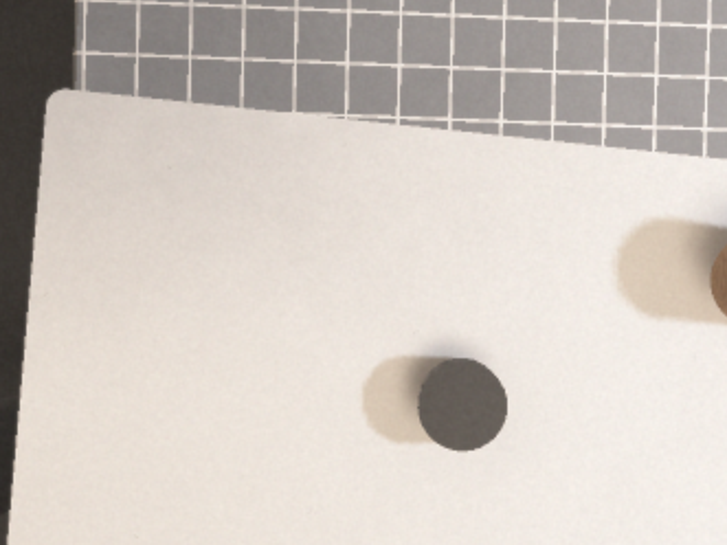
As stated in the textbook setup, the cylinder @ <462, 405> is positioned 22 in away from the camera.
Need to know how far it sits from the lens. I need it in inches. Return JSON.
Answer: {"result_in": 22}
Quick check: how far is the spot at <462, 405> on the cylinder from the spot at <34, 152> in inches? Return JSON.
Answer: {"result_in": 47}
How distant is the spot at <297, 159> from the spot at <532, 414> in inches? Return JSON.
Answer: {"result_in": 8.3}
